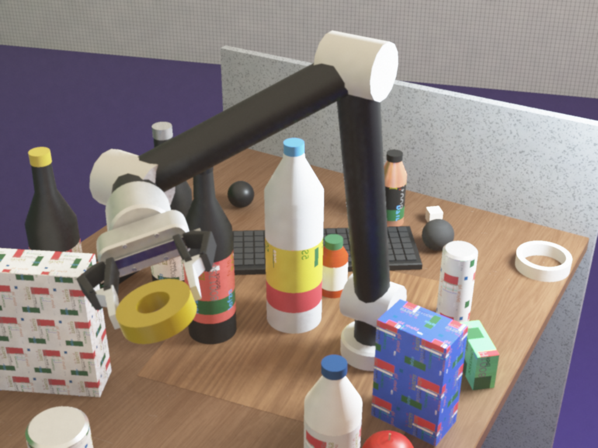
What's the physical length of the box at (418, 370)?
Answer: 0.177 meters
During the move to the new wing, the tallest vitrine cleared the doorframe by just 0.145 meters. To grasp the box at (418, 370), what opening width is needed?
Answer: 0.115 meters
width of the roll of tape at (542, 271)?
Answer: 0.091 meters
